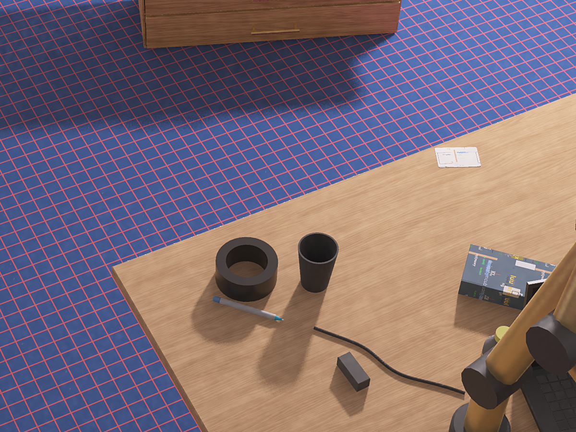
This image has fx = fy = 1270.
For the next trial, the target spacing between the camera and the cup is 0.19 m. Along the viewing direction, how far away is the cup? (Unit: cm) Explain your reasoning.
True size ≈ 6.5 cm
Edge pixels: (298, 256), (333, 267)
Apparent size = √((333 − 298)² + (267 − 256)²) = 37 px
Depth = focal length × true size / apparent size = 1270 × 6.5 / 37 = 223.1 cm
